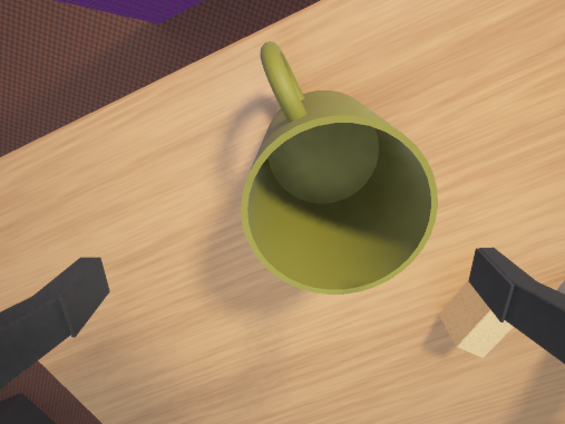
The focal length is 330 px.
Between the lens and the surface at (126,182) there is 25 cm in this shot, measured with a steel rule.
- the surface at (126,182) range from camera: 25 cm
